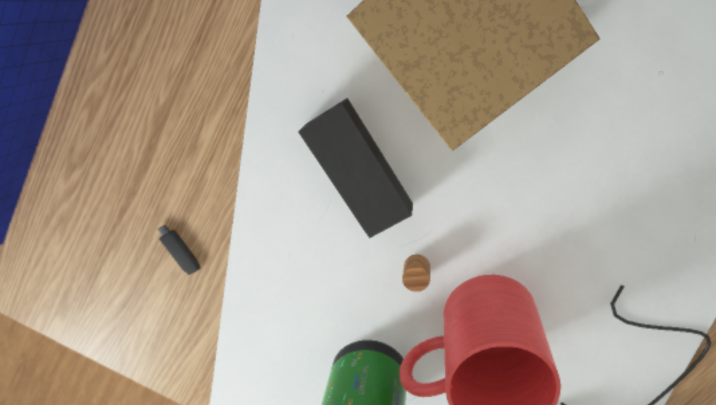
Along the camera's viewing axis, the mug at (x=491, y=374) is 0.42 m out.
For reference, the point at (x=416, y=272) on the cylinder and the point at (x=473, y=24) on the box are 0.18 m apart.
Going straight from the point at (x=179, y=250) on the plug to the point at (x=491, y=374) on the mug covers 0.26 m.
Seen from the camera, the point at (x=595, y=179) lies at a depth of 0.38 m.
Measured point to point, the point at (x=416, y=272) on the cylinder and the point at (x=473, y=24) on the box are 0.18 m apart.
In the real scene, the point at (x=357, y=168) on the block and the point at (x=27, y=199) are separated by 0.27 m, point to point.
